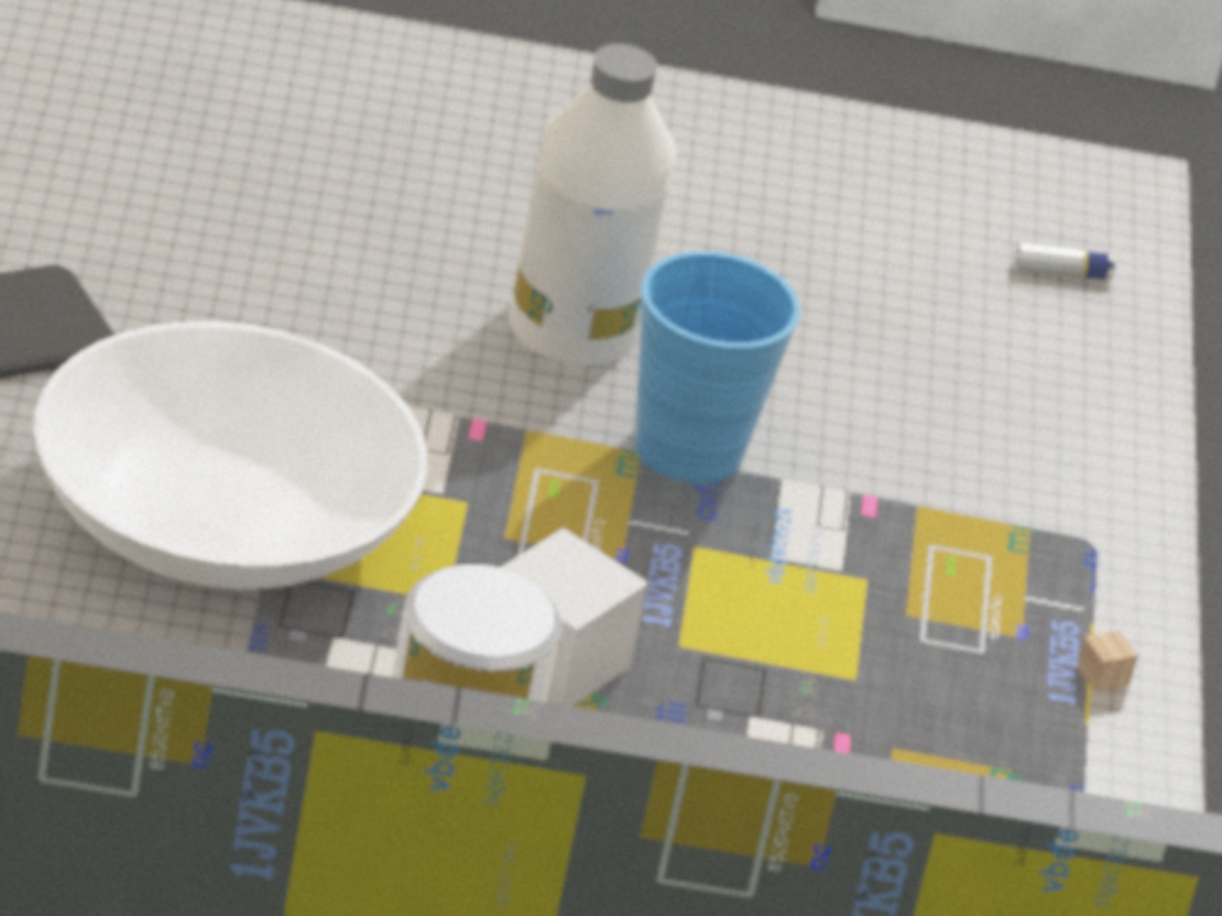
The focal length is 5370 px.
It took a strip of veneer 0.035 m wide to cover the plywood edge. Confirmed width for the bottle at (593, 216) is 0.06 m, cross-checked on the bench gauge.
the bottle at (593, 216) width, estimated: 0.06 m
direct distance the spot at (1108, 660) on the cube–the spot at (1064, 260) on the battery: 0.31 m
